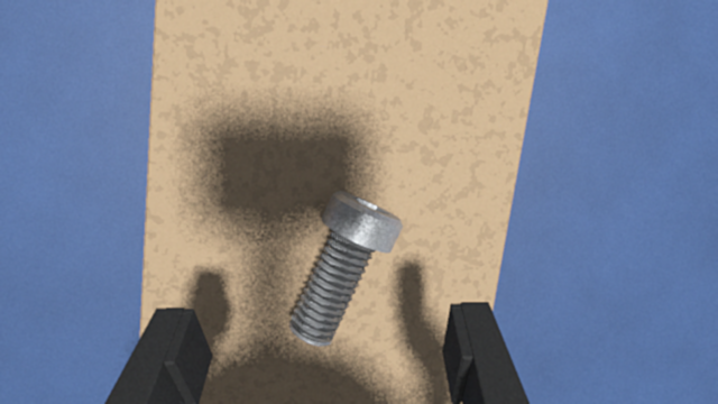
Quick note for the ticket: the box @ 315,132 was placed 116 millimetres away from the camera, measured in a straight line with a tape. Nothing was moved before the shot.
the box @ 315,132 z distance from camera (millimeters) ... 116
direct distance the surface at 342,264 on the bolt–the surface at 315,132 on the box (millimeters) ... 36
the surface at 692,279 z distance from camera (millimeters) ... 176
